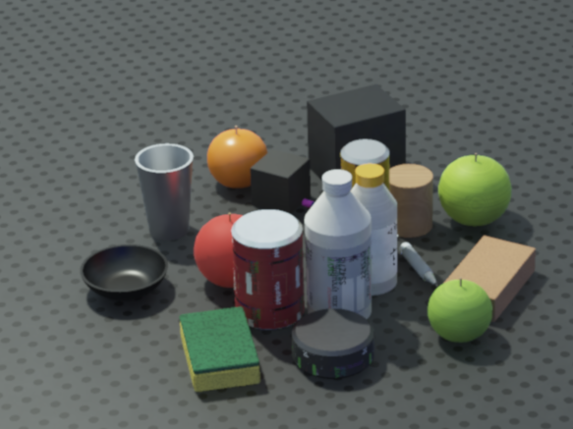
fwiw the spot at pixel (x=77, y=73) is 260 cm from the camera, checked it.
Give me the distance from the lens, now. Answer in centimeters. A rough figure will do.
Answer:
260 cm
